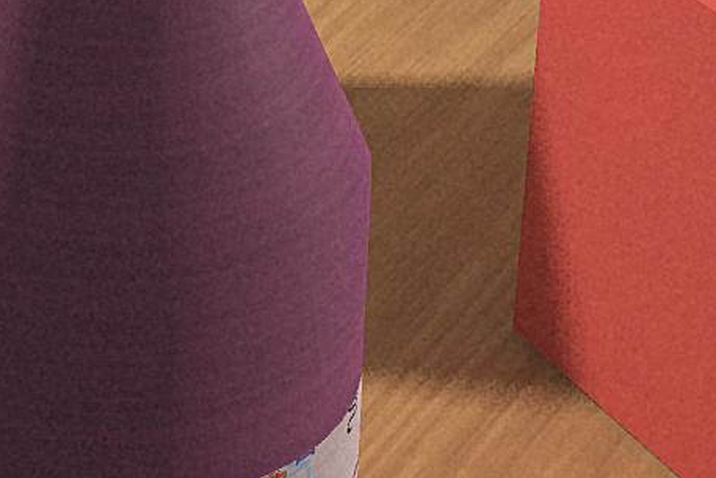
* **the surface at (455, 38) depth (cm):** 86
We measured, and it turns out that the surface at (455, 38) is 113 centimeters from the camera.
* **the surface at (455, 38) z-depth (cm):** 113
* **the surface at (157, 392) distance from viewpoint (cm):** 53
